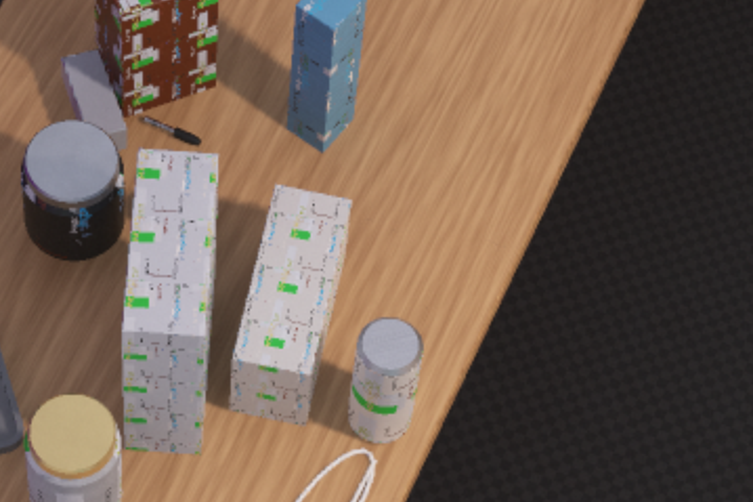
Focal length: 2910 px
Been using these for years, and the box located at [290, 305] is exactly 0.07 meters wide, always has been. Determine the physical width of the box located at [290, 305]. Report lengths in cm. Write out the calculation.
Real span = 7.0 cm (as stated)
So the width is 7.0 cm.
